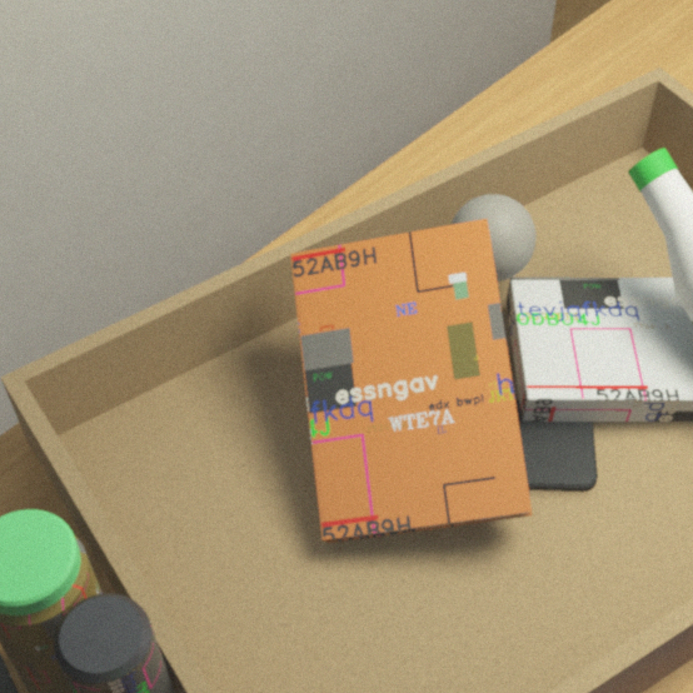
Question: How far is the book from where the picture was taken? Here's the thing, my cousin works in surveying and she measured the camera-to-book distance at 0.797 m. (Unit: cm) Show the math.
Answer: Depth: about 79.7 cm (your figure)
There's nothing to calculate: the depth is 79.7 cm.
